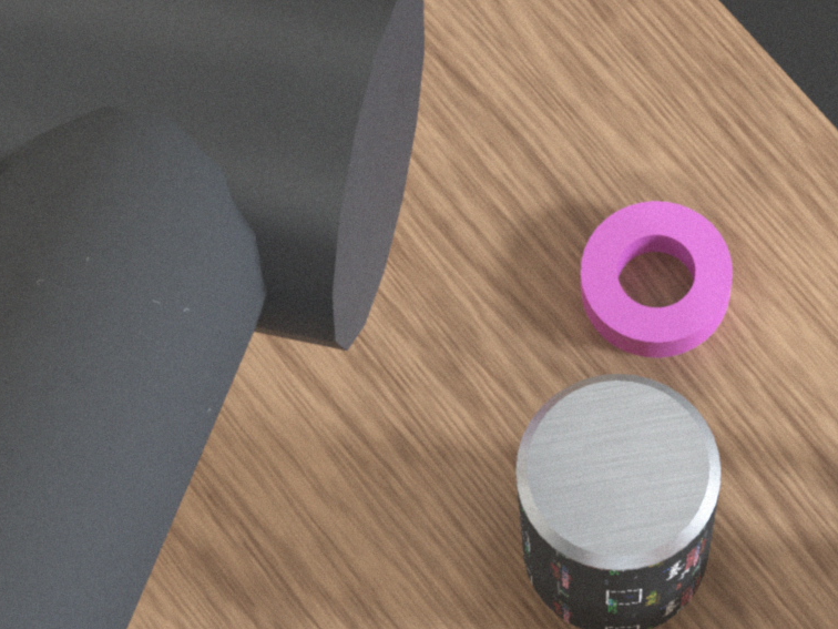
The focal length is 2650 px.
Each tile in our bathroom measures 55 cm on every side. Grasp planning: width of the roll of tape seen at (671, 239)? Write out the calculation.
Distance ≈ 107.7 cm
Edges: (580, 273), (731, 285)
Apparent span = √((731 - 580)² + (285 - 273)²) = 151 px
Real span = distance × apparent span / focal length = 107.7 × 151 / 2650 = 6.1 cm
